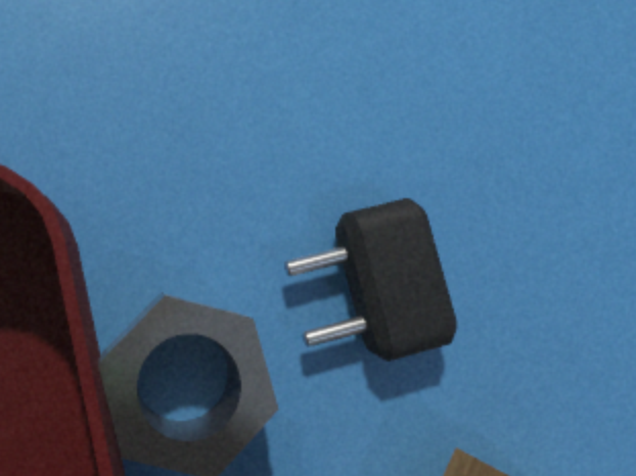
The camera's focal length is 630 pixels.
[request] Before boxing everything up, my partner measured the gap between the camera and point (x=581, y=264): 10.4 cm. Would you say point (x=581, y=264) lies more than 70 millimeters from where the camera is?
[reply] Yes
